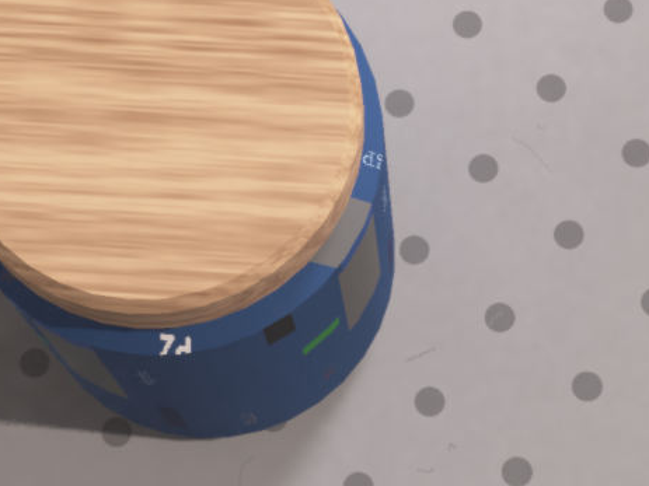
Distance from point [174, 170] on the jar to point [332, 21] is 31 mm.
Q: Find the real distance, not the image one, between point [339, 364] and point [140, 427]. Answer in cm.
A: 4.2
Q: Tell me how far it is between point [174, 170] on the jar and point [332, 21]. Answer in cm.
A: 3.1
